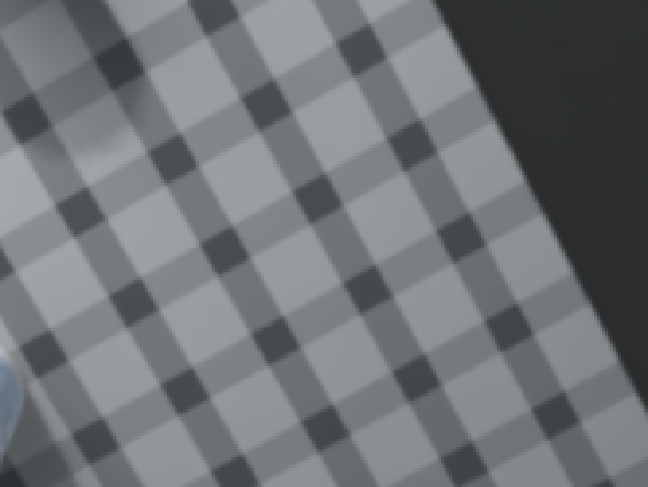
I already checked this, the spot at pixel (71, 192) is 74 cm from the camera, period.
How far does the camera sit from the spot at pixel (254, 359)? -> 77.7 cm
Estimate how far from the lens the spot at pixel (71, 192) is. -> 74 cm
